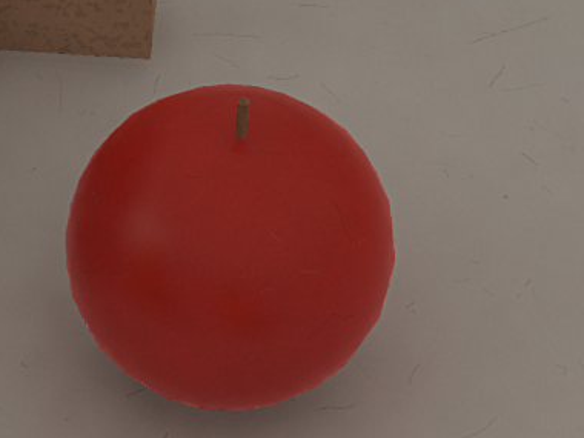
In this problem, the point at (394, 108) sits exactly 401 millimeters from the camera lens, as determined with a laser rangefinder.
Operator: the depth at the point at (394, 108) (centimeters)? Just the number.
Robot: 40.1
